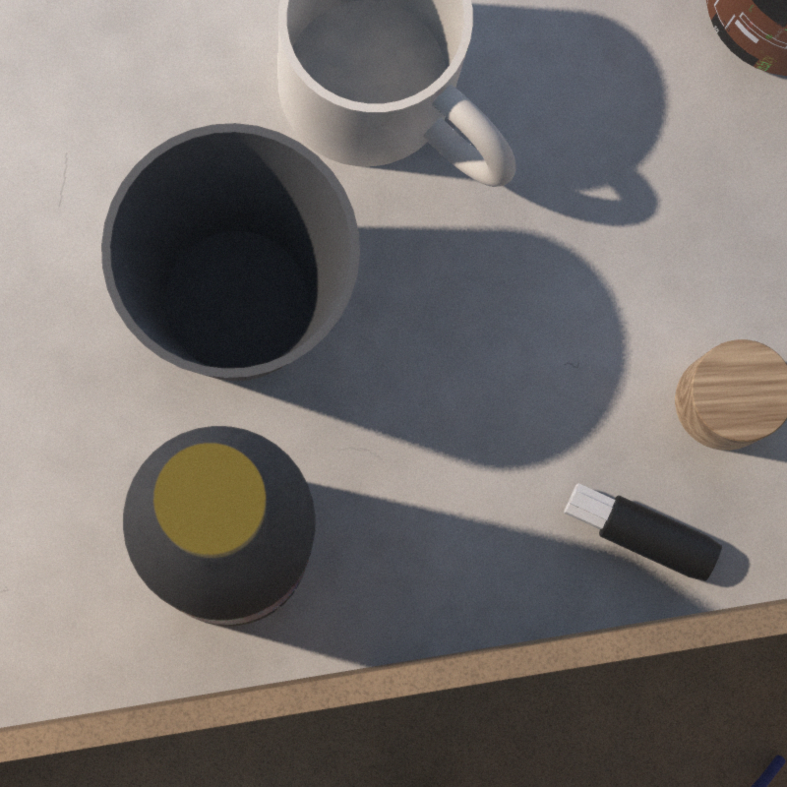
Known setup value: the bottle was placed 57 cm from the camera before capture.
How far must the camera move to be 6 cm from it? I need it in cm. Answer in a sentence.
That comes to 51 cm.

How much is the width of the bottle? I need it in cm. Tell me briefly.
5.9 cm

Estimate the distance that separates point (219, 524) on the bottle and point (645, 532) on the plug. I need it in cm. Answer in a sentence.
I get 26.4 cm.

